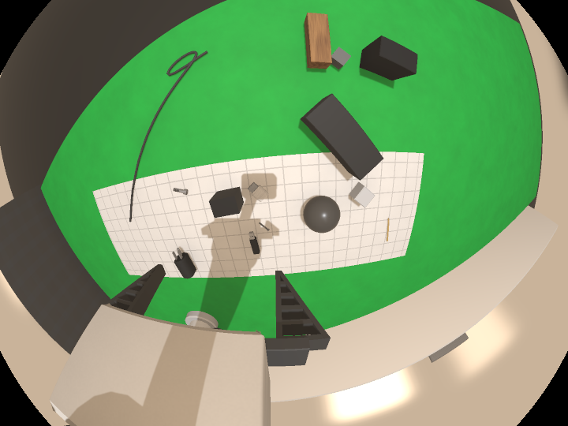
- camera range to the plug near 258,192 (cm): 29.3
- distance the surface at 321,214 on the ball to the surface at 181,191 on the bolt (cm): 22.2
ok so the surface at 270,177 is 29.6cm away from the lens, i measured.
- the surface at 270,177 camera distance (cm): 29.6
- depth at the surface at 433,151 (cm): 28.2
